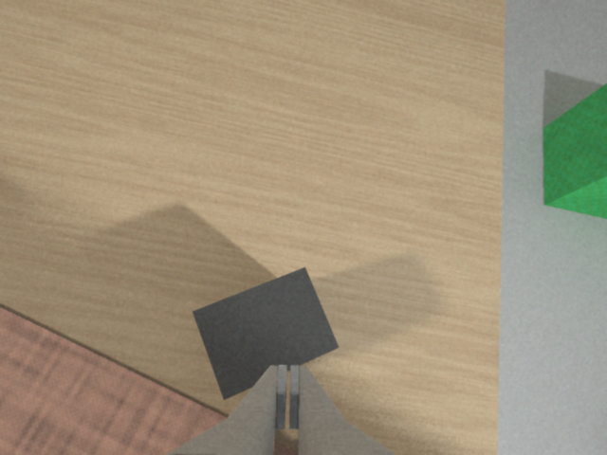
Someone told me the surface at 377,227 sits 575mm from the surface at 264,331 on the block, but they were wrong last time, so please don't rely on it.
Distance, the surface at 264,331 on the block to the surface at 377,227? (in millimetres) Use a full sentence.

A string stretched from the surface at 264,331 on the block to the surface at 377,227 would measure 115mm.

